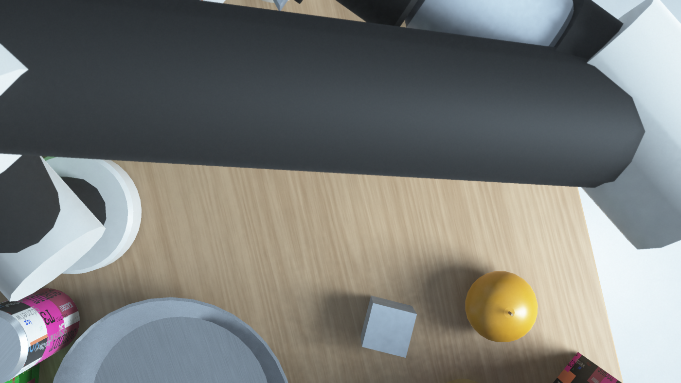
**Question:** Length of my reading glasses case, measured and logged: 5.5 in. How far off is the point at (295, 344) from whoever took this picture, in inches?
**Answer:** Approximately 27.1 in.

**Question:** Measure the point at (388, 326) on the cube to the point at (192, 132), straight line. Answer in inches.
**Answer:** Approximately 16.7 in.

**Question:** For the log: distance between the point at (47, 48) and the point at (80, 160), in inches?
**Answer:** Approximately 17.3 in.

